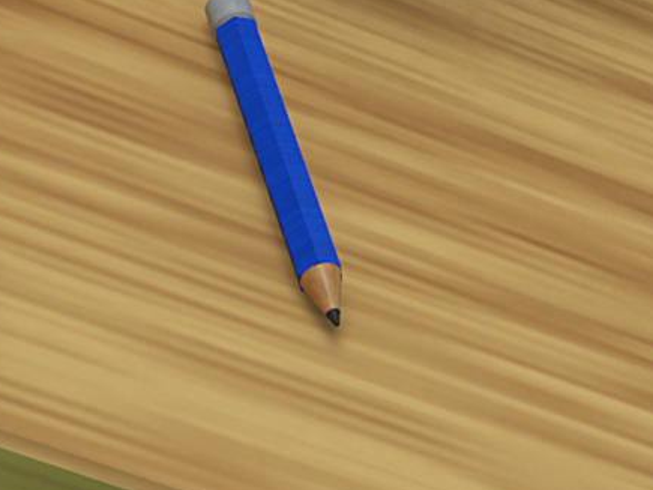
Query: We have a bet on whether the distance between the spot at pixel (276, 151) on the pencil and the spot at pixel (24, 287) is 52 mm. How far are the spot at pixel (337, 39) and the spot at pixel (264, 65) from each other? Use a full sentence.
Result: Measured point to point, the spot at pixel (337, 39) and the spot at pixel (264, 65) are 35 mm apart.
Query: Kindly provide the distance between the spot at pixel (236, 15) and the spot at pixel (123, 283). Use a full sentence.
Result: The vector from the spot at pixel (236, 15) to the spot at pixel (123, 283) has a length of 79 mm.
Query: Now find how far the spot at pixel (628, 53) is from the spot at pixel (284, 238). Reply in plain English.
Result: Straight-line distance, the spot at pixel (284, 238) to the spot at pixel (628, 53): 131 mm.
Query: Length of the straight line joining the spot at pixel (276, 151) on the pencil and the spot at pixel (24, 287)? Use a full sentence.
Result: As the crow flies, the spot at pixel (276, 151) on the pencil to the spot at pixel (24, 287) is 67 mm.
